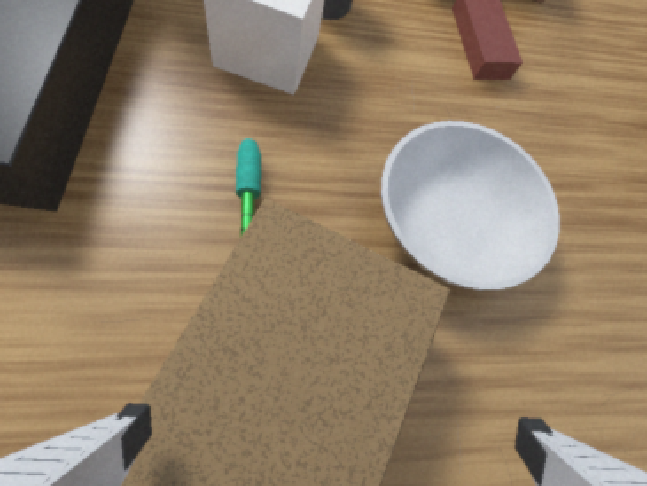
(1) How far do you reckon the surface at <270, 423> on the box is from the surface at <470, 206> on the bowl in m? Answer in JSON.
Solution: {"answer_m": 0.16}
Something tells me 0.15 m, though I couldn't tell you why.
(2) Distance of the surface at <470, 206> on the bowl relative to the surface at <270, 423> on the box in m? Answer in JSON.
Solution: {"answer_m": 0.16}
